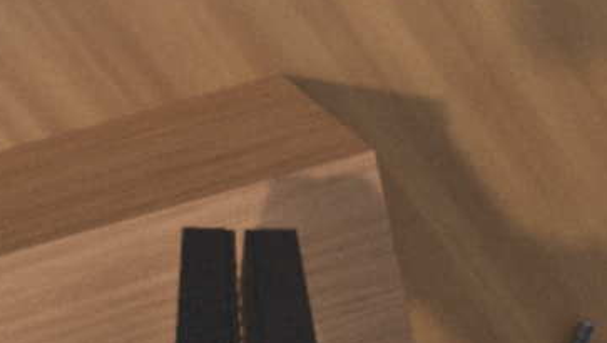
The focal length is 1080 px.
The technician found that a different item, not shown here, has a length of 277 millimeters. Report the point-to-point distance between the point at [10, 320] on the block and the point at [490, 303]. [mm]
Approx. 125 millimeters.
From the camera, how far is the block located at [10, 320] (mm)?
Approx. 156 millimeters.
